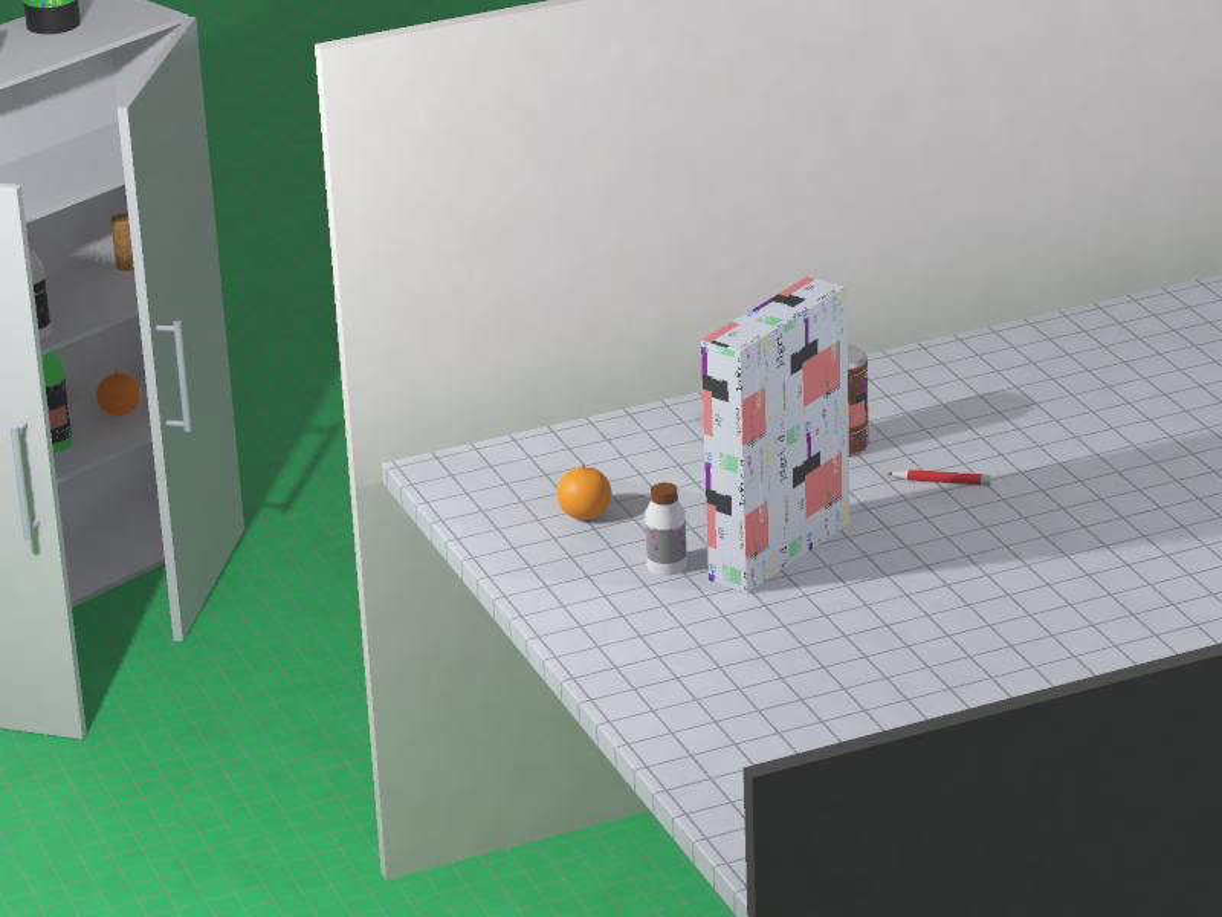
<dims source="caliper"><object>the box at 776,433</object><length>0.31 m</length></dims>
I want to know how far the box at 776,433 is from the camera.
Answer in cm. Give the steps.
True size = 31.0 cm (given)
Edge pixels: (773, 297), (777, 571)
Apparent size = √((777 − 773)² + (571 − 297)²) = 274 px
Focal length ≈ 3910 px
Depth = focal length × true size ÷ apparent size = 3910 × 31.0 ÷ 274 = 442.4 cm
